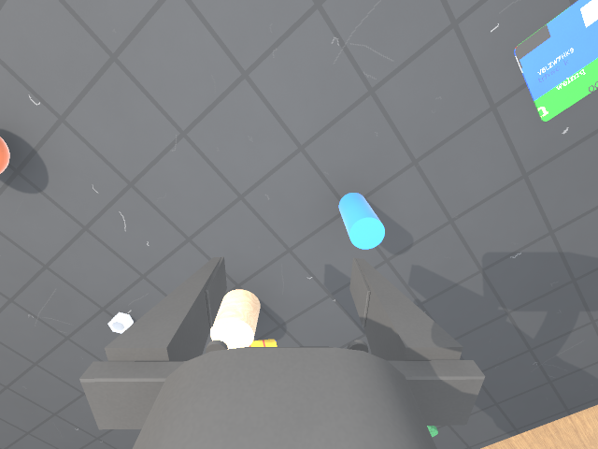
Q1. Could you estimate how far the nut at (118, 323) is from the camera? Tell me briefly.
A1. Looks like 0.251 meters.

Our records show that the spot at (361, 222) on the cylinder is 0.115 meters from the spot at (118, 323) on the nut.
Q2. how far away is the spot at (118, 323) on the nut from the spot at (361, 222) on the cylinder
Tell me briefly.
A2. The stated value is 0.115 meters.

